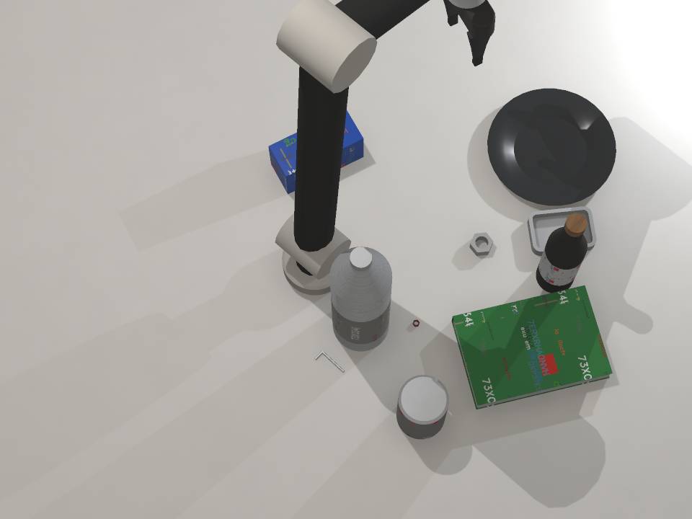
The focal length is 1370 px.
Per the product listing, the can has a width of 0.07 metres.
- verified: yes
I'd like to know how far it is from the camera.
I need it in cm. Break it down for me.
Actual size: about 7.0 cm (your figure)
Edges: (398, 402), (446, 412)
Size in the image = sqrt((446 - 398)^2 + (412 - 402)^2) = 49 px
Distance from the camera = focal length * actual size / size in the image = 1370 * 7.0 / 49 = 195.7 cm
